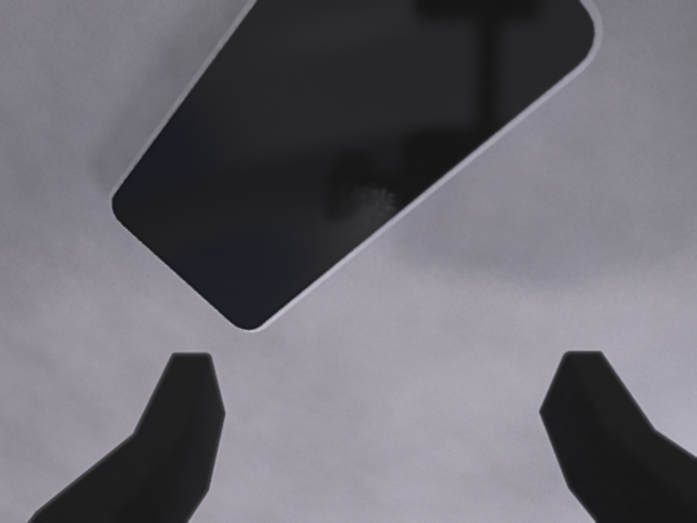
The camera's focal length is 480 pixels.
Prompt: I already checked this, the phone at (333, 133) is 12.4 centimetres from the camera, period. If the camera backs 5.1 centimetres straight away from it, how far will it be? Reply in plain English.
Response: Going by the figure you gave, it's 17.5 centimetres.

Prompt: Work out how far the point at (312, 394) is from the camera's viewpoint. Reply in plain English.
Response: That's 18 centimetres.

